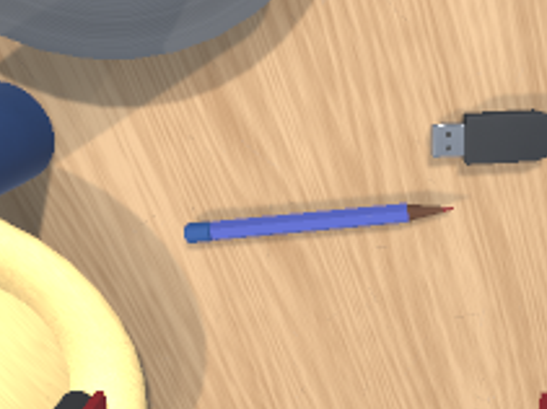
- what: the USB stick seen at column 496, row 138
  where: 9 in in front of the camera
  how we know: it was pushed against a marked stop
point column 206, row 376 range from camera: 12 in
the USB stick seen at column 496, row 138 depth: 9 in
